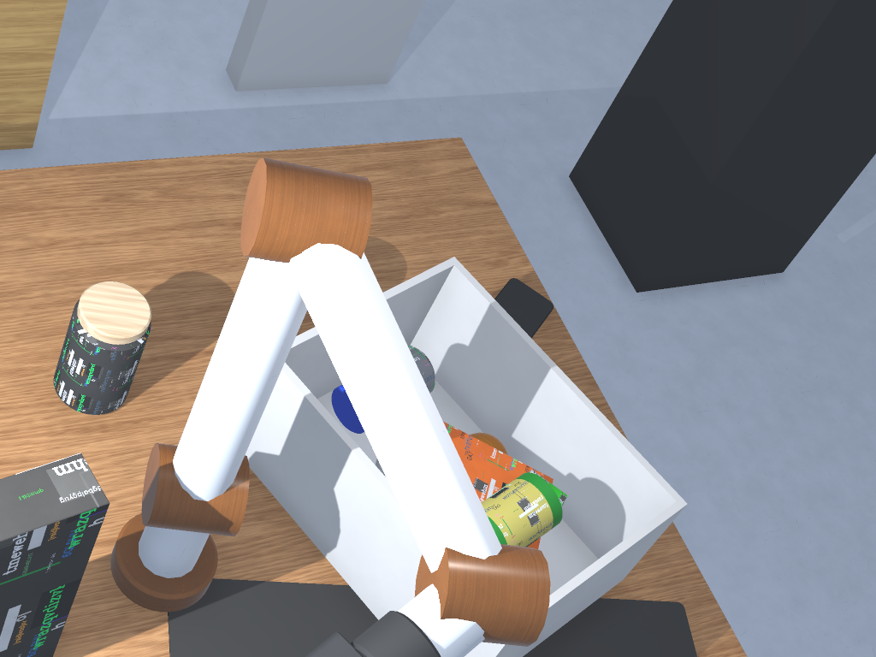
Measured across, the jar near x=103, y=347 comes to 0.08 meters.
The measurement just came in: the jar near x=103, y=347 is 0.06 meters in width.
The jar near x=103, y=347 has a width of 0.06 meters.
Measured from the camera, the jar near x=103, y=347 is 1.29 meters away.
